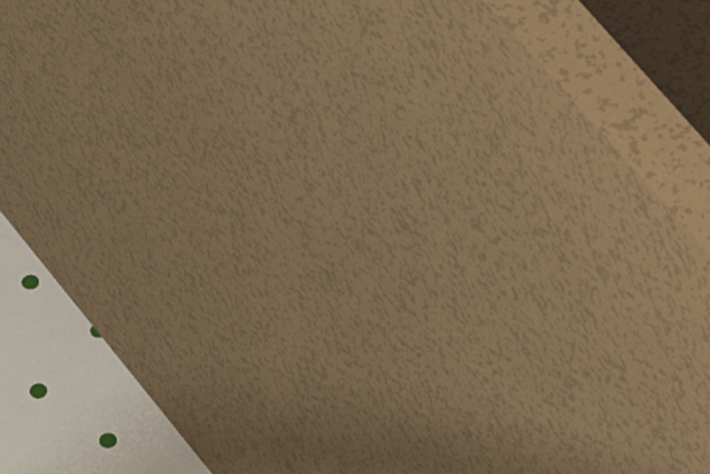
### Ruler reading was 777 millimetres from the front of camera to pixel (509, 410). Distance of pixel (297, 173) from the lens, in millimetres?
About 804 millimetres.

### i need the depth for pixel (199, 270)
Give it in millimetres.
About 871 millimetres.

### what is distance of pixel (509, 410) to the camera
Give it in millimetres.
777 millimetres.

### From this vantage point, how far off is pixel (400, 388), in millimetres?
About 814 millimetres.

